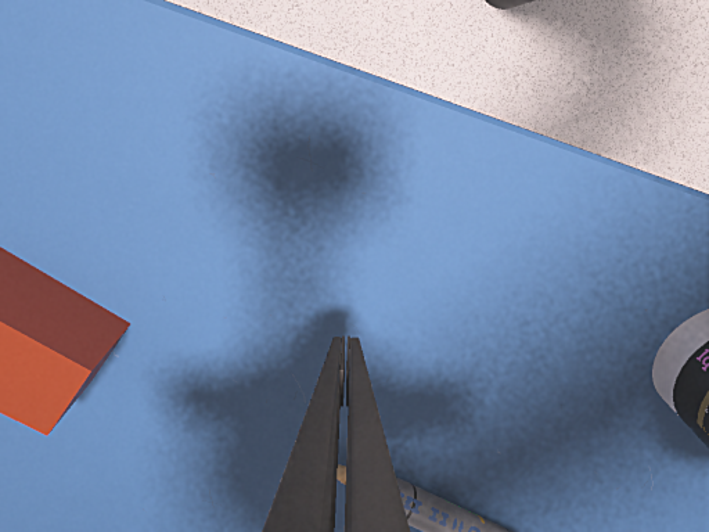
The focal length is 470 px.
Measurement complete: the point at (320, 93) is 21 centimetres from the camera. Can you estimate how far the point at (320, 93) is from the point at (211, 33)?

5 centimetres

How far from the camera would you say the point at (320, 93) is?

21 centimetres

